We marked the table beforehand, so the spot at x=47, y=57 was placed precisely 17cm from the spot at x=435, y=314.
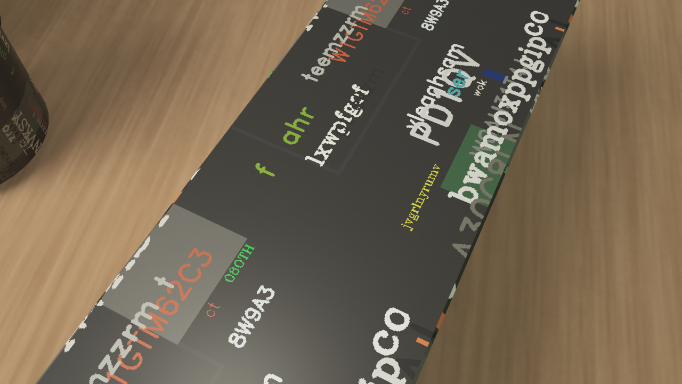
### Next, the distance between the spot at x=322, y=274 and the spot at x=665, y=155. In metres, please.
0.138 m

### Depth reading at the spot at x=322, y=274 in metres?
0.112 m

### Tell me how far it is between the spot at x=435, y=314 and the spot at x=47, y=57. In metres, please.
0.17 m

